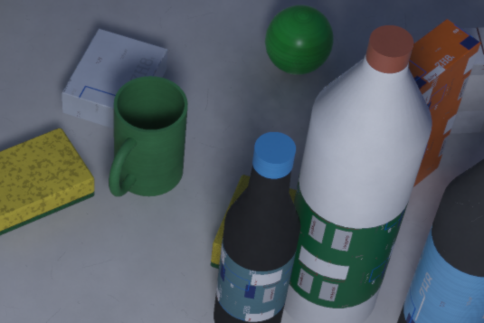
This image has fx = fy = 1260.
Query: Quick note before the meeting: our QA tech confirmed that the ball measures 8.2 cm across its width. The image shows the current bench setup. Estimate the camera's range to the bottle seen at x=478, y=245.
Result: roughly 117.6 cm
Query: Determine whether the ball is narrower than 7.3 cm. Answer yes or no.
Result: no
